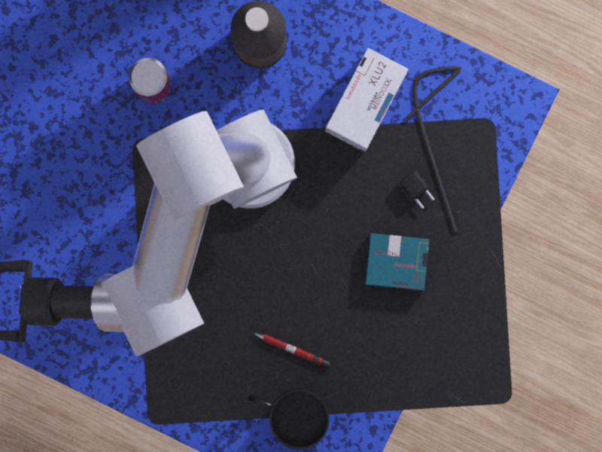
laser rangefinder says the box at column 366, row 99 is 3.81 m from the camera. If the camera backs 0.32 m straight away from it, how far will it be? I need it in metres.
That comes to 4.13 m.
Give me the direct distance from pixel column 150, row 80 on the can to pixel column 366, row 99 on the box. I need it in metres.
It comes to 0.31 m.
